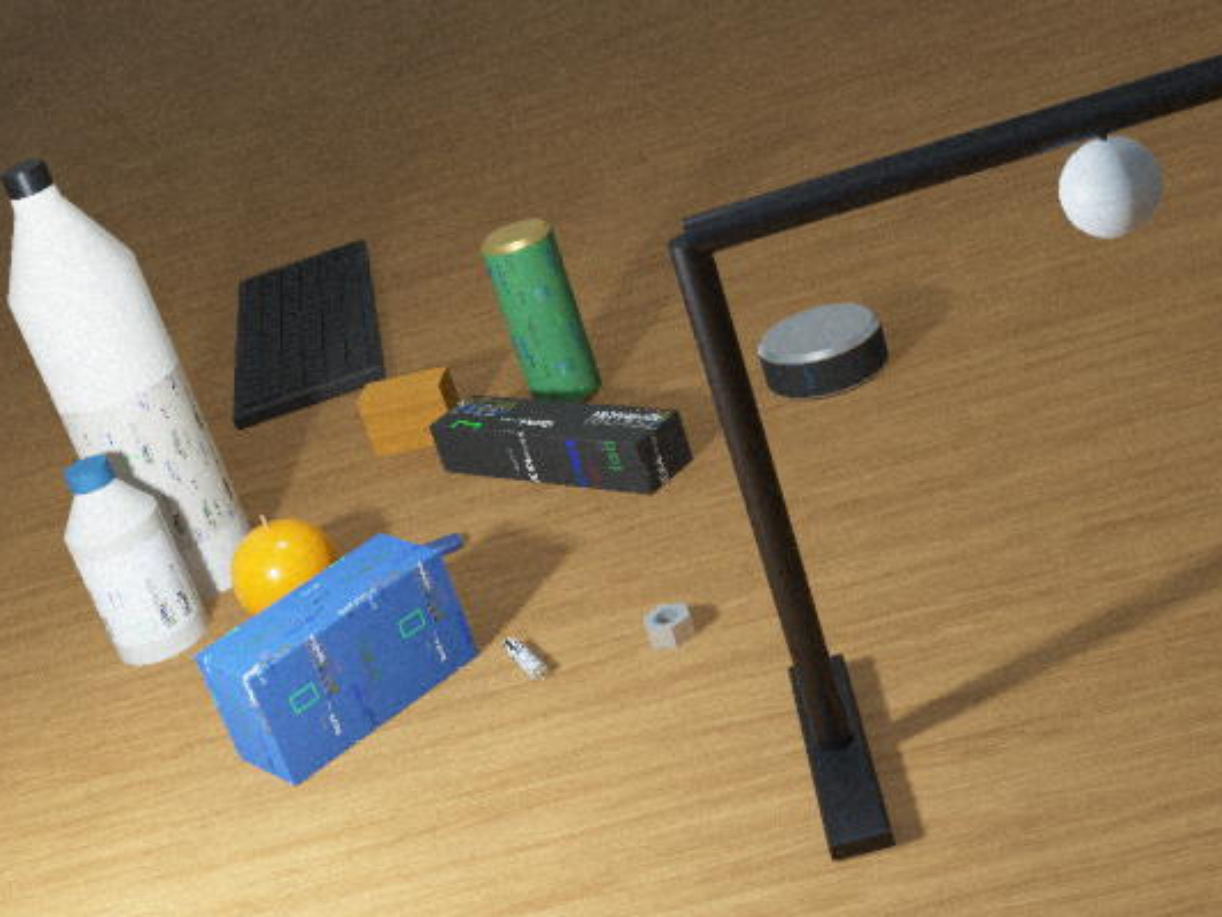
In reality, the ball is 4.1 cm wide.
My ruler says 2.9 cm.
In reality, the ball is 2.9 cm wide.
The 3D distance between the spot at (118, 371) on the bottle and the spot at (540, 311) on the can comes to 22.1 cm.
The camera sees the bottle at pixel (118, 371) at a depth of 95.2 cm.
